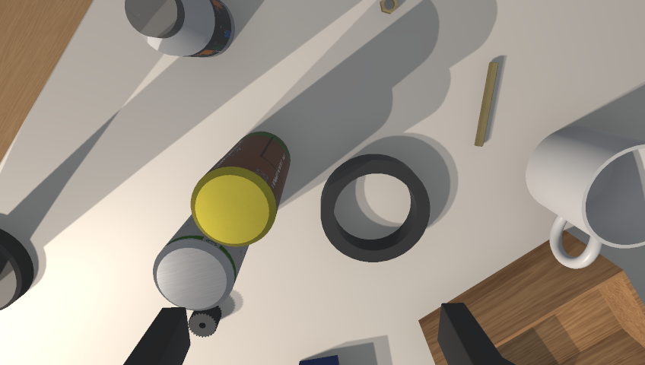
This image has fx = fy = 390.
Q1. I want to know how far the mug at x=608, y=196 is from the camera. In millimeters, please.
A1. 363 mm

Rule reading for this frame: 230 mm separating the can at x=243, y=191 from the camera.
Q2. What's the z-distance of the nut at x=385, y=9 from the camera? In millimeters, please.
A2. 317 mm

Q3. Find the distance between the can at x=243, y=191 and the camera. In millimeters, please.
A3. 230 mm

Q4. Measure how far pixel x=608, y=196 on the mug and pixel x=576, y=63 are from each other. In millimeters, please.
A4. 125 mm

